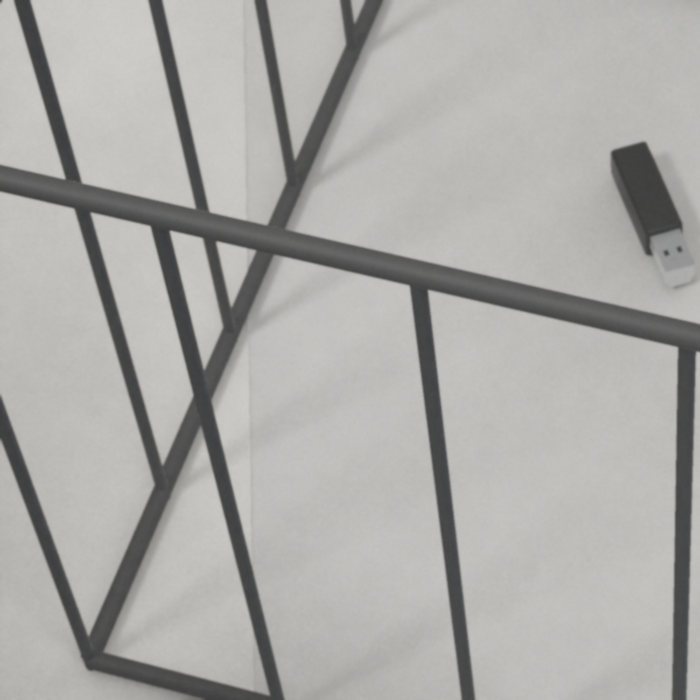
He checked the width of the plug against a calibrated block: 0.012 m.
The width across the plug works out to 0.012 m.
